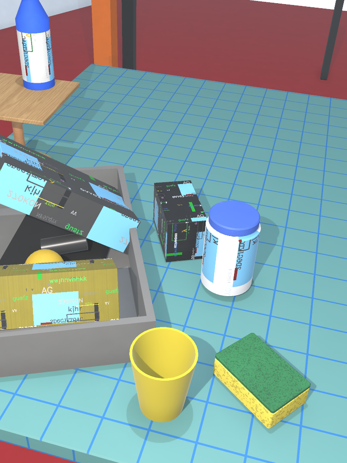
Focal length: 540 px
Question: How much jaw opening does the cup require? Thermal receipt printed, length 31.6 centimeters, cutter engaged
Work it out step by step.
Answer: Depth ≈ 62.0 cm
Opposite edges: (134, 380), (194, 368)
Size in pixels = √((194 - 134)² + (380 - 368)²) = 61 px
True size = depth · size in pixels / focal length = 62.0 · 61 / 540 = 7.0 cm
